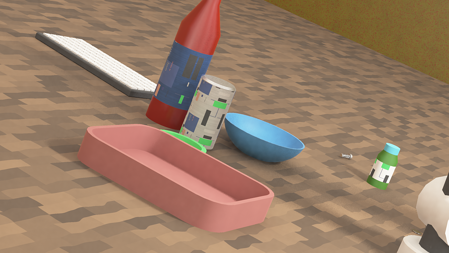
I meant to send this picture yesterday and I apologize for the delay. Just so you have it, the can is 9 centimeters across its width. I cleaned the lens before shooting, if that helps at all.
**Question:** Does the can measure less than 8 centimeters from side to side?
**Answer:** no

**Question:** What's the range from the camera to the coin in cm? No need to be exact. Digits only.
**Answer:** 284

